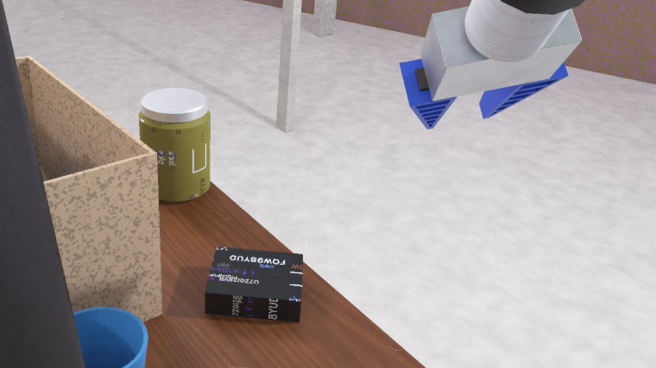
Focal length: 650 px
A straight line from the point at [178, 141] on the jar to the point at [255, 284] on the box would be 21 centimeters long.
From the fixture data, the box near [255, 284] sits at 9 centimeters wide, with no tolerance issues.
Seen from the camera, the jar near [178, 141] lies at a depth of 76 centimeters.
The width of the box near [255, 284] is 9 centimeters.
